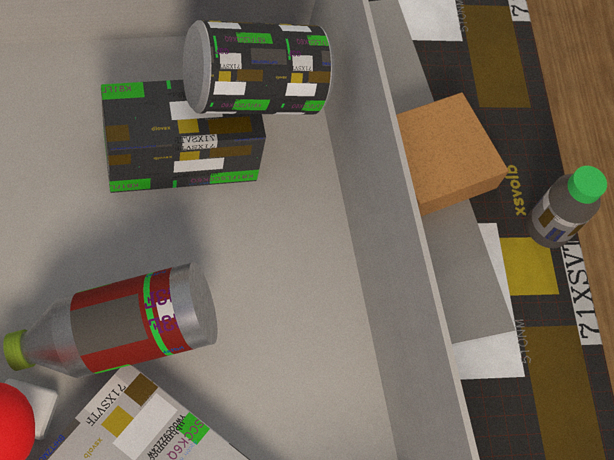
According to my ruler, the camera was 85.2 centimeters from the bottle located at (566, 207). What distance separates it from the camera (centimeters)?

85.2 cm

